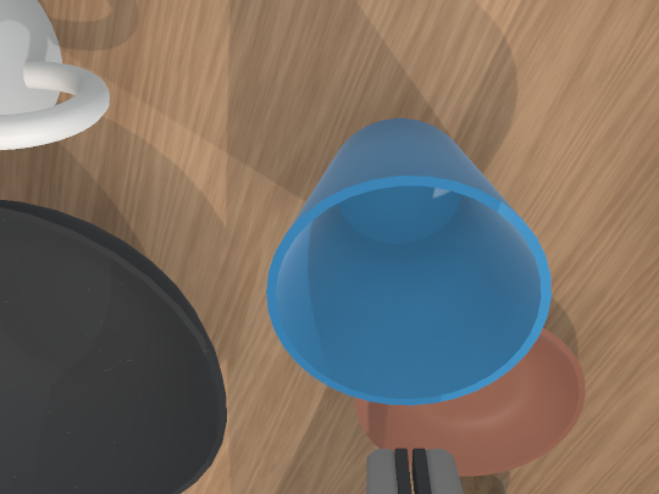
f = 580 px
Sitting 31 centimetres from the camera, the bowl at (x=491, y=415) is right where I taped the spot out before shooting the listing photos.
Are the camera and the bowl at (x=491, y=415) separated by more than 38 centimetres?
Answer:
Nope.
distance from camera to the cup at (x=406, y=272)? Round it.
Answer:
24 centimetres.
